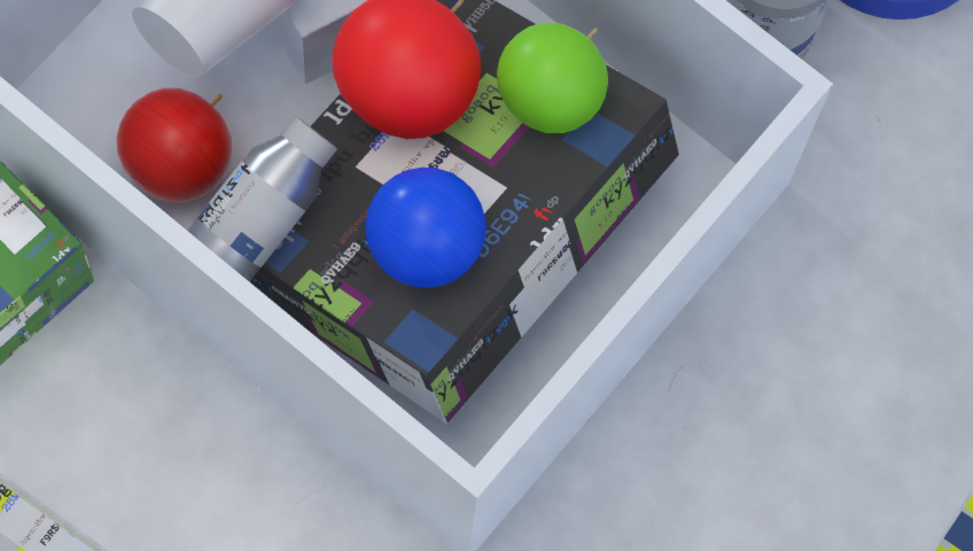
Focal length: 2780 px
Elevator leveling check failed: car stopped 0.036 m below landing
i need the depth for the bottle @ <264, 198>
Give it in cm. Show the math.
Actual span ~ 8.6 cm
Opposite edges: (218, 255), (316, 132)
Span in the image = sqrt((316 - 218)**2 + (255 - 132)**2) = 157 px
Depth = focal length * actual span / span in the image = 2780 * 8.6 / 157 = 152.3 cm
